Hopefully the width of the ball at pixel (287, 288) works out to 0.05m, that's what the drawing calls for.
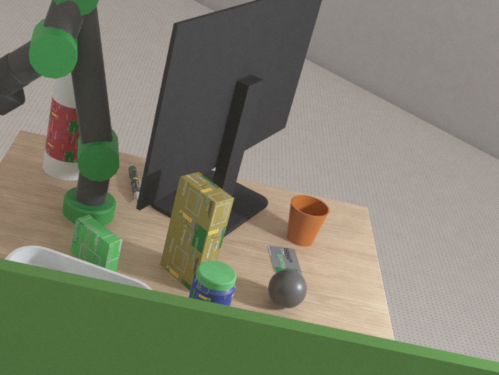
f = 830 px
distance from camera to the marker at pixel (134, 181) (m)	1.64
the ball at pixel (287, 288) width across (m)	0.06
